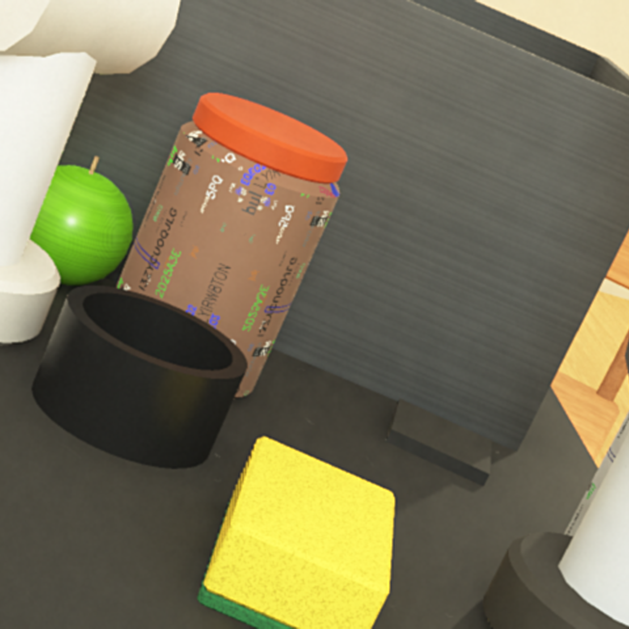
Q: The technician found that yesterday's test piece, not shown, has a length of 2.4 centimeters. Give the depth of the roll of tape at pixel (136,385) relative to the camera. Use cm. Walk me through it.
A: Physical size: about 8.8 cm
Opposite edges: (48, 342), (226, 413)
Size in the image = sqrt((226 - 48)^2 + (413 - 342)^2) = 192 px
Focal length: about 1560 px
Distance from the camera = focal length * physical size / size in the image = 1560 * 8.8 / 192 = 71.5 cm
